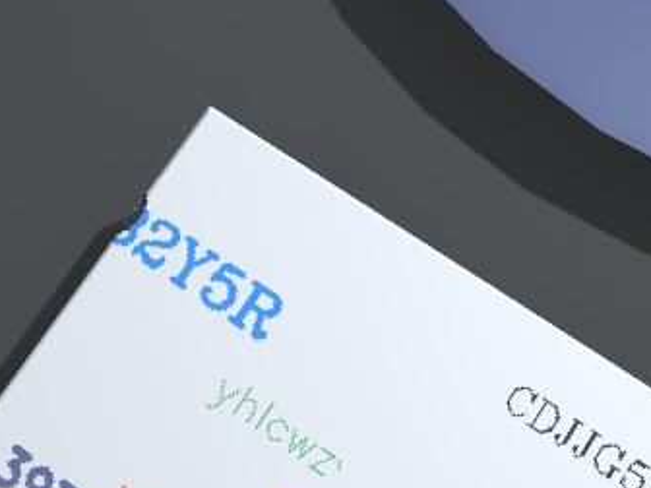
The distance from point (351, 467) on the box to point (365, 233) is 3.3 cm.
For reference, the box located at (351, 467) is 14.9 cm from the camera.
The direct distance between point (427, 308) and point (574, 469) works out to 3.2 cm.
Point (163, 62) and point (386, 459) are 9.7 cm apart.
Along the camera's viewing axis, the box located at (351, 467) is 14.9 cm out.
